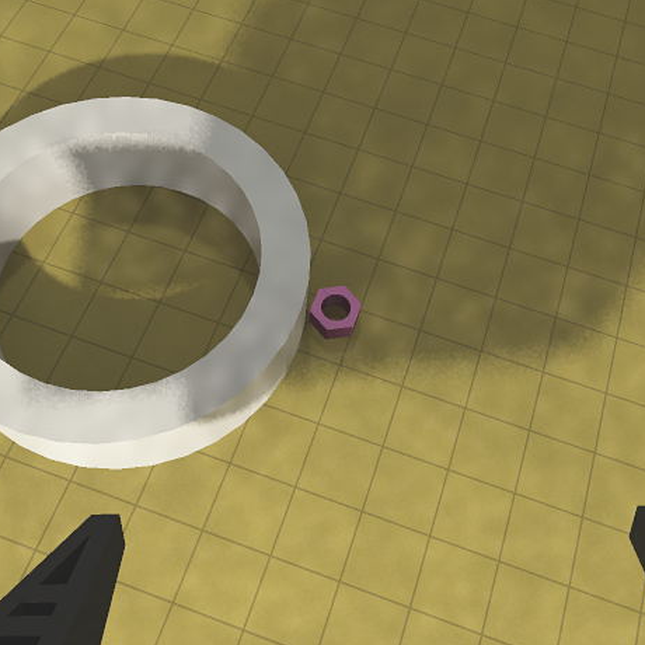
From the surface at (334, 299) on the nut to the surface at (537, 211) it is 7.3 centimeters.
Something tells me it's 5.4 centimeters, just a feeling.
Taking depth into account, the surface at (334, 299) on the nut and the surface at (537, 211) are 7.3 centimeters apart.
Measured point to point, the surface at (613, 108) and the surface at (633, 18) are 4.5 centimeters apart.
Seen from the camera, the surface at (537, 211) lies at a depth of 22.3 centimeters.
